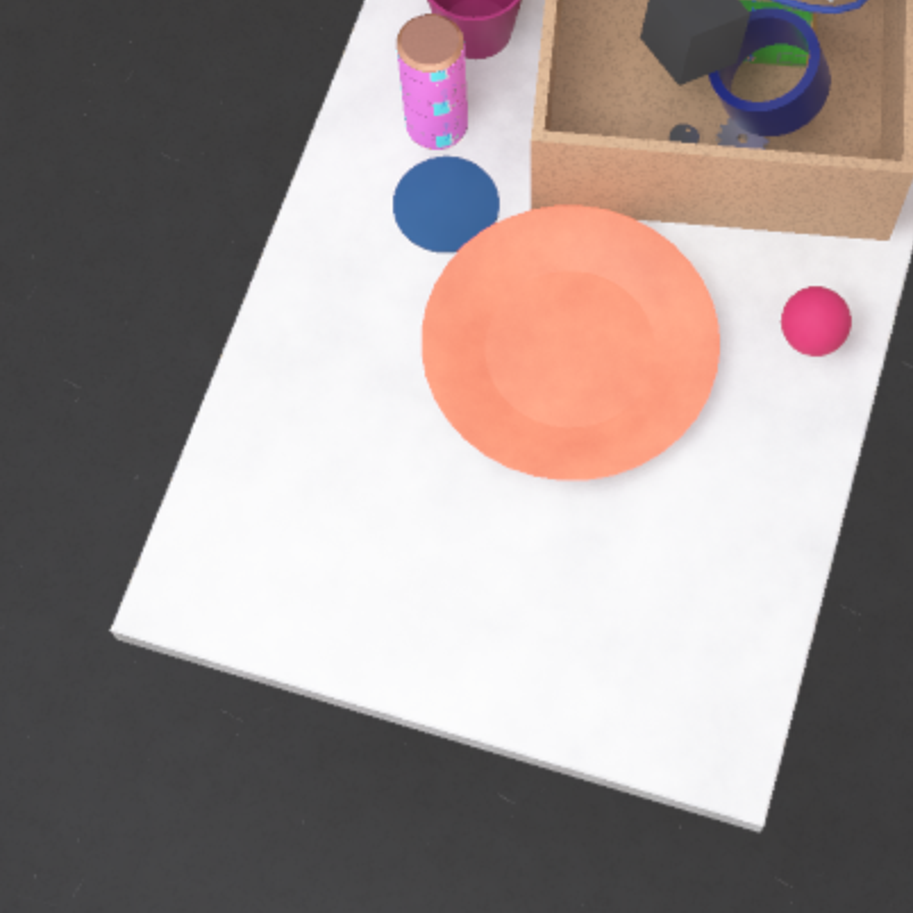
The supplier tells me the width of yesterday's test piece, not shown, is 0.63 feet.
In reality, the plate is 0.8 feet wide.
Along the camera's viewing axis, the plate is 5.2 feet out.
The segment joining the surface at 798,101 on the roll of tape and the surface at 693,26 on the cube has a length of 0.4 feet.
